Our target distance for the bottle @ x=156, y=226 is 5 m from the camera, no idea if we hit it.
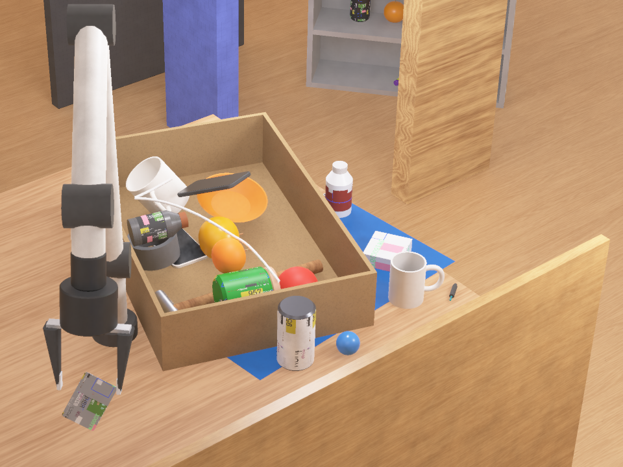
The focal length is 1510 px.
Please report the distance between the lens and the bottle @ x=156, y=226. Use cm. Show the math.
Actual size: about 5.0 cm
Edge pixels: (155, 213), (161, 238)
Size in the image = sqrt((161 - 155)^2 + (238 - 213)^2) = 26 px
Depth = focal length * actual size / size in the image = 1510 * 5.0 / 26 = 290.4 cm
